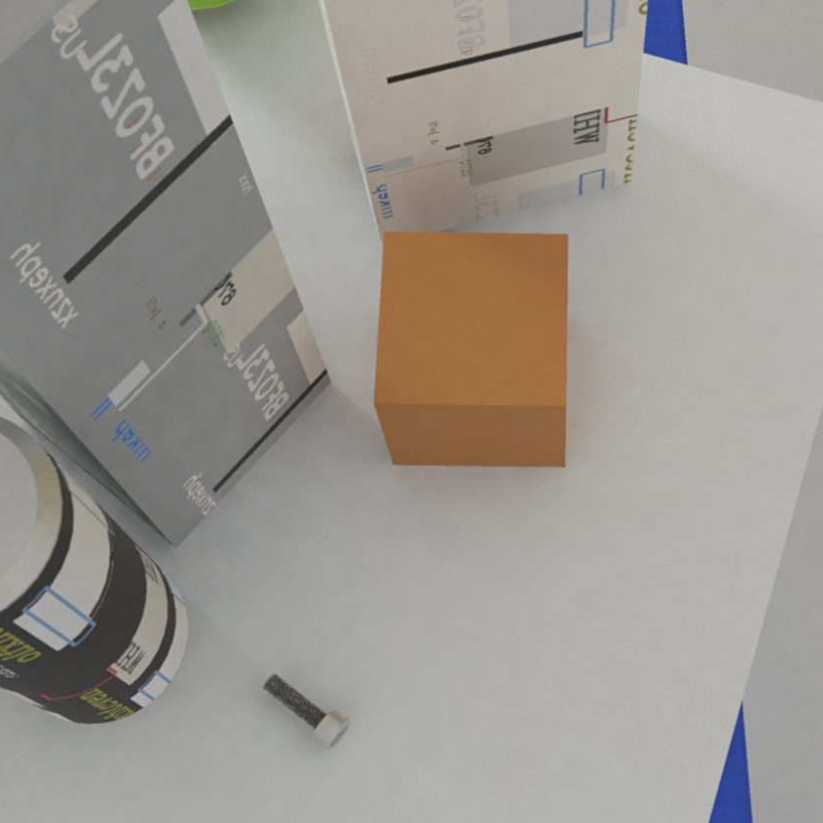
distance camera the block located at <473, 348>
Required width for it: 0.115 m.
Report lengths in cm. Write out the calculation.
True size ≈ 5.5 cm
Endpoints: (377, 348), (566, 350)
Apparent size = sqrt((566 - 377)^2 + (350 - 348)^2) = 189 px
Focal length ≈ 1500 px
Distance = focal length * true size / apparent size = 1500 * 5.5 / 189 = 43.7 cm
